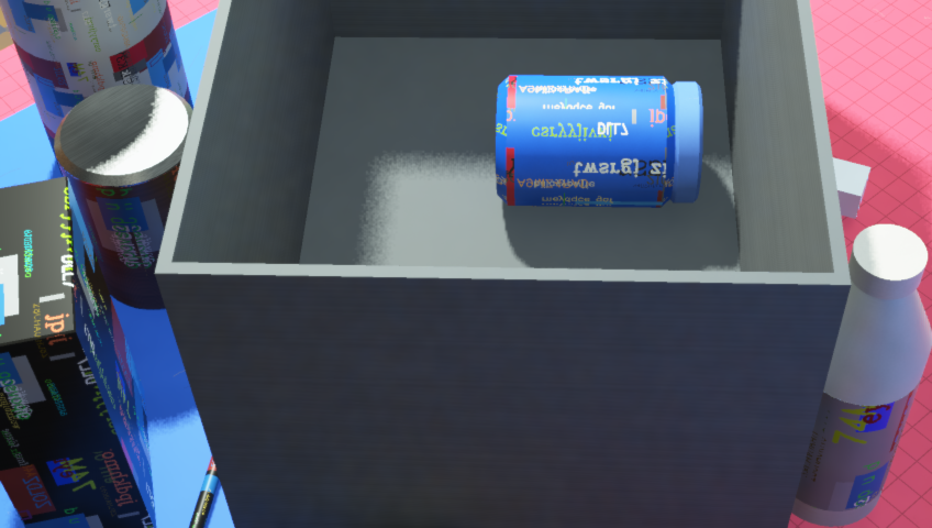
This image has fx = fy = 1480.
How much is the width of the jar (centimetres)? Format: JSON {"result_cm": 7}
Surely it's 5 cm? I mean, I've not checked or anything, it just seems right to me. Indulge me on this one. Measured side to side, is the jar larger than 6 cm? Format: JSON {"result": true}
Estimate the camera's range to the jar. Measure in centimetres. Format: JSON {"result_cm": 81}
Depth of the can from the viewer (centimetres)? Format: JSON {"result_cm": 75}
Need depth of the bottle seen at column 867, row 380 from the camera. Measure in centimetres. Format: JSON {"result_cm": 63}
